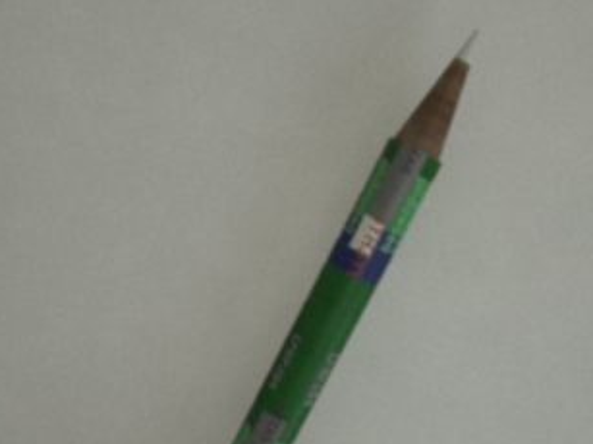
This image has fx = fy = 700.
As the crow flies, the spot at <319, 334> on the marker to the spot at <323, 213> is 2.6 cm.
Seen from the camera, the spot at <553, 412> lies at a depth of 15.3 cm.
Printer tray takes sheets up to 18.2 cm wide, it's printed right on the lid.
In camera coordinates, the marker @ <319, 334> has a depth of 13.8 cm.
